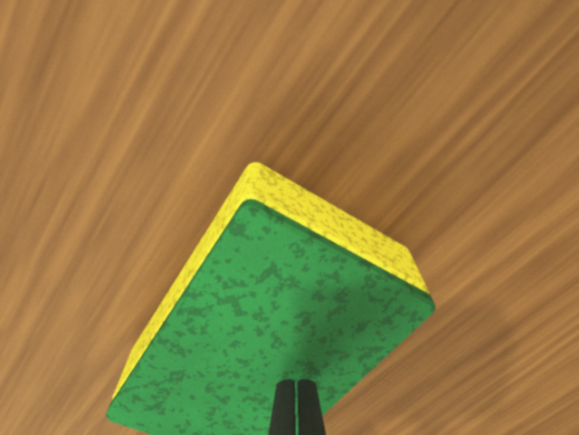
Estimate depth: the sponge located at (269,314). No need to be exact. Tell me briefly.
Roughly 0.13 metres.
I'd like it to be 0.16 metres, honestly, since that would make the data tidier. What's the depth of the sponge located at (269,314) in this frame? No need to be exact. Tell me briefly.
The depth is 0.13 metres.
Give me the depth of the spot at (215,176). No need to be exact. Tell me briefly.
Maybe 0.14 metres.
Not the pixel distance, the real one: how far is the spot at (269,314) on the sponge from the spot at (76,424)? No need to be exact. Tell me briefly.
Looks like 0.15 metres.
